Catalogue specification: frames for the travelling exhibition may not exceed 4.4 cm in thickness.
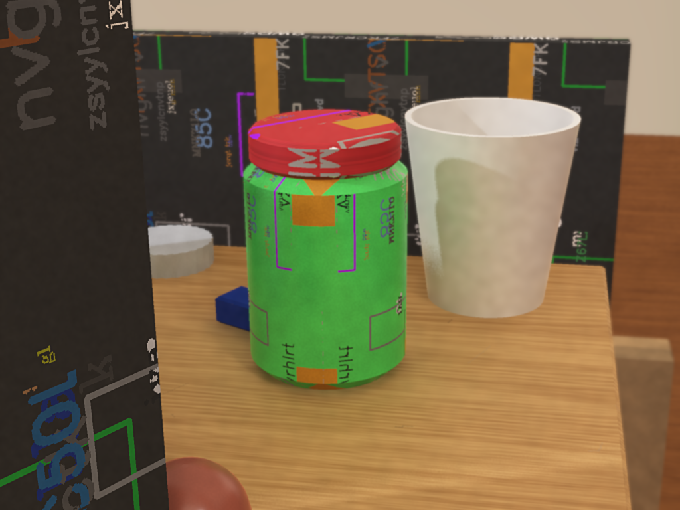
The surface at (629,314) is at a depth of 285.5 cm.
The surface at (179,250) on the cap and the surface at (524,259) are 18.9 cm apart.
